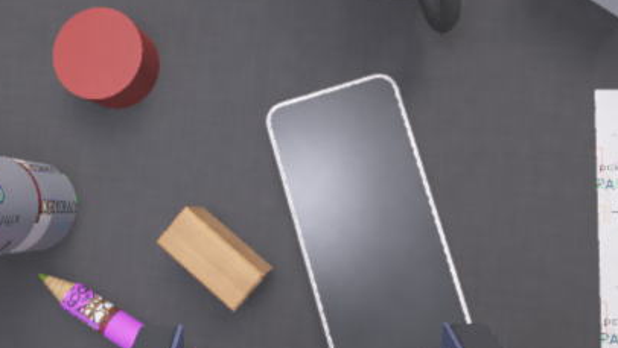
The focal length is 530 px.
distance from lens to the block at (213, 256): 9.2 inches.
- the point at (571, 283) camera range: 10.1 inches
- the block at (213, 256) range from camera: 9.2 inches
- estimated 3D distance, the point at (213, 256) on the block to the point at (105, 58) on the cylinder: 4.3 inches
